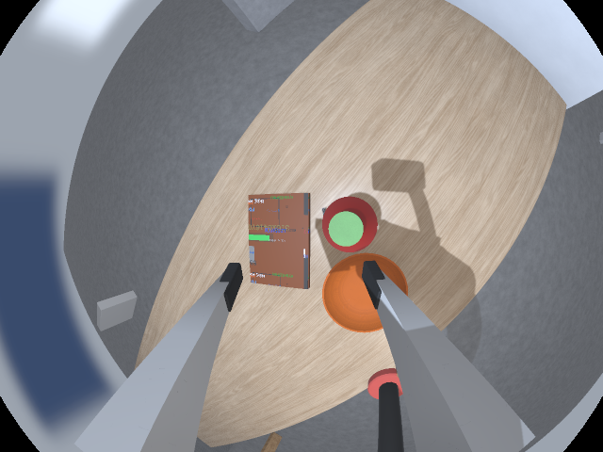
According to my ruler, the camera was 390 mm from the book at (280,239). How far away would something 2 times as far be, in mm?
780 mm
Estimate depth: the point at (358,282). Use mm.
364 mm
